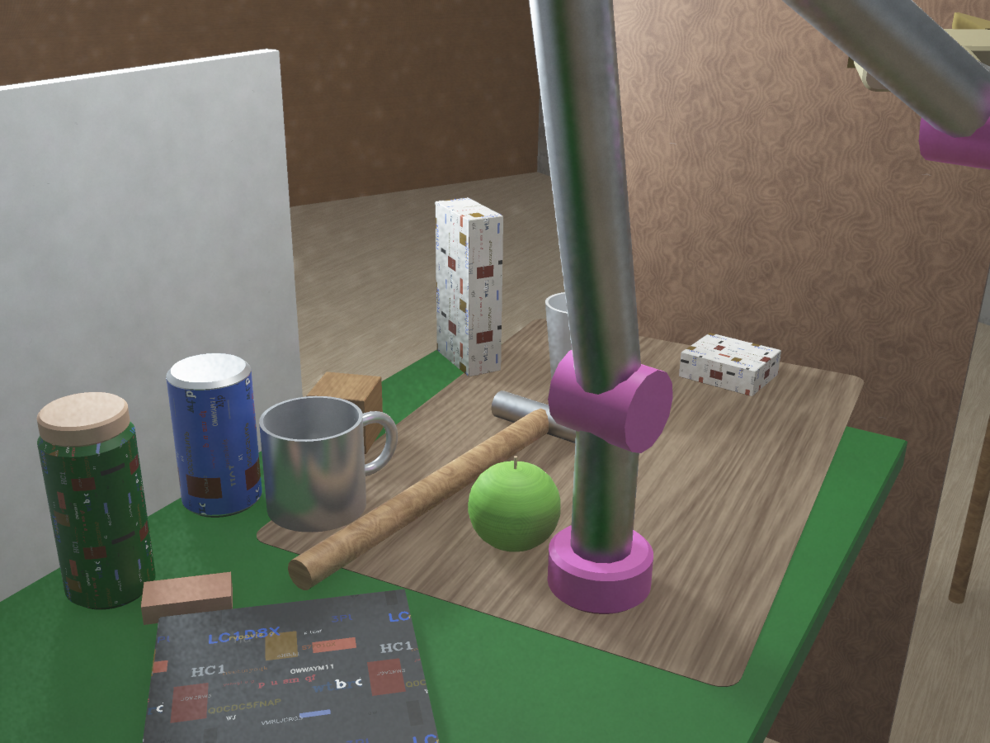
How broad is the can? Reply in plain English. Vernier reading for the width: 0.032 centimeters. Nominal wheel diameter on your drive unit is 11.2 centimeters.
It looks closer to 6.3 centimeters, so I'd double-check that 0.032 centimeters.
